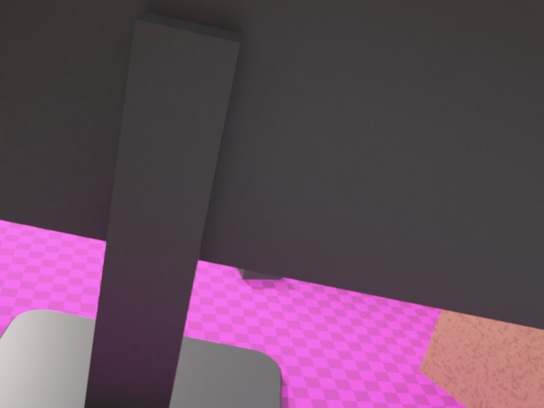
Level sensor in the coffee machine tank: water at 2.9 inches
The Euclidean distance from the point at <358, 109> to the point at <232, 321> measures 11.4 inches.
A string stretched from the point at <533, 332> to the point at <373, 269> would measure 6.8 inches.
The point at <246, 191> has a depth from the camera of 16.4 inches.
